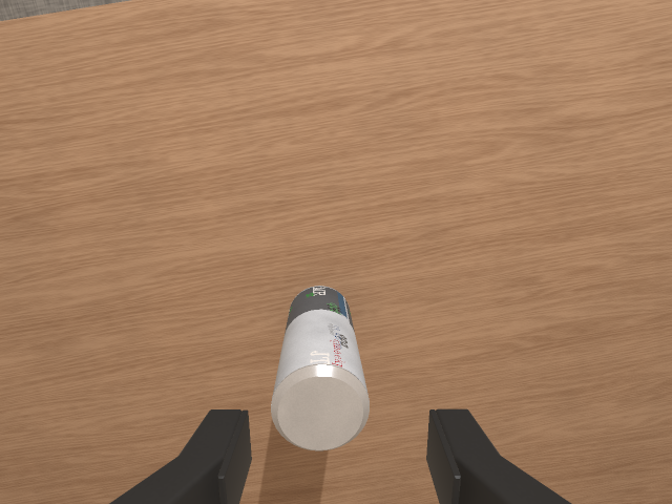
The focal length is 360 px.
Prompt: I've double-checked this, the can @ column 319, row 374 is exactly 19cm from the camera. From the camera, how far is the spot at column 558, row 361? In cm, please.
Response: The depth is 35.1cm.

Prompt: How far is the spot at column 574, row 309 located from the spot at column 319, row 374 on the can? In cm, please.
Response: 27.5cm

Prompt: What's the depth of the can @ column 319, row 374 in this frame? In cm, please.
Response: Using the given value, 19cm.

